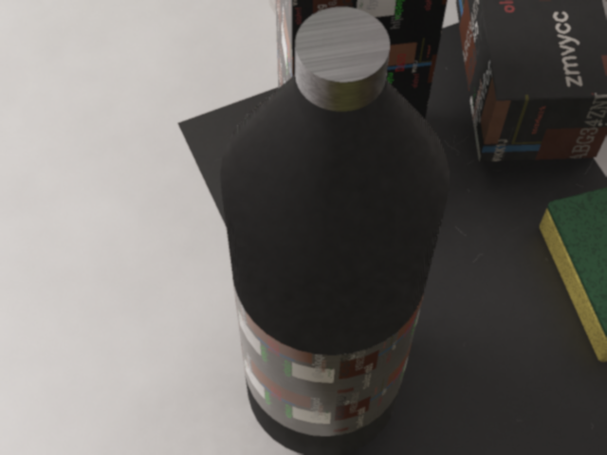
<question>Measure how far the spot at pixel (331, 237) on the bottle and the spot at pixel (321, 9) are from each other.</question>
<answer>approximately 159 millimeters</answer>
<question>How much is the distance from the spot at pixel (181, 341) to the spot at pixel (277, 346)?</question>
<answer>approximately 173 millimeters</answer>
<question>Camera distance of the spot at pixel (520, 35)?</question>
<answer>approximately 637 millimeters</answer>
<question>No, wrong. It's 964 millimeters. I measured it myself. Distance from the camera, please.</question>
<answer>964 millimeters</answer>
